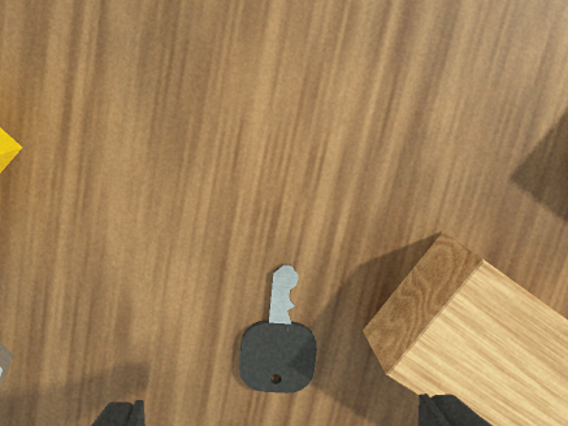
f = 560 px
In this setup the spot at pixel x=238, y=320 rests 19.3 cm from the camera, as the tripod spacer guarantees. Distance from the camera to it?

19.3 cm

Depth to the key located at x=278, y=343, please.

19.3 cm

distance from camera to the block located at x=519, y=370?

17.1 cm

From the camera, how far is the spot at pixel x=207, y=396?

19.9 cm

